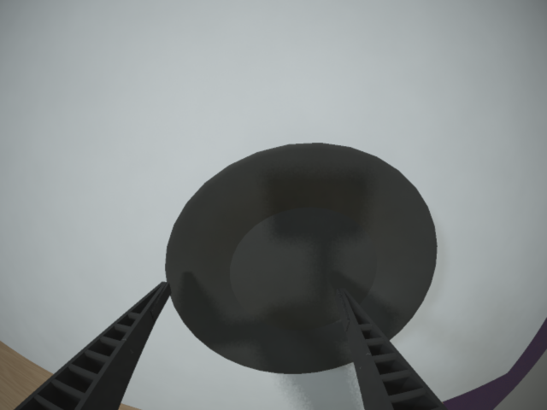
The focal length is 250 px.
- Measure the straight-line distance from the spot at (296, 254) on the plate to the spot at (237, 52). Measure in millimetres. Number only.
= 121
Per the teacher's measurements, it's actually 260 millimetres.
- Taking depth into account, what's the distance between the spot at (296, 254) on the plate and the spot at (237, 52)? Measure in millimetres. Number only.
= 260
